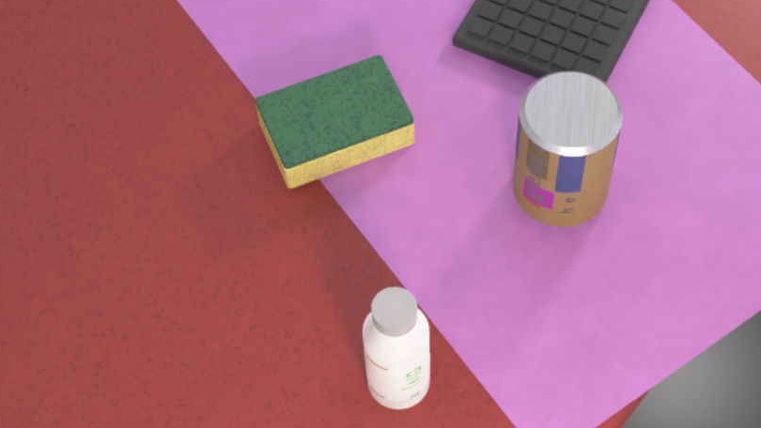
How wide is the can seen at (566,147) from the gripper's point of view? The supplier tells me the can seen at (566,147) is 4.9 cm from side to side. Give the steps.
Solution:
Real span ≈ 4.9 cm (your figure)
Answer: 4.9 cm
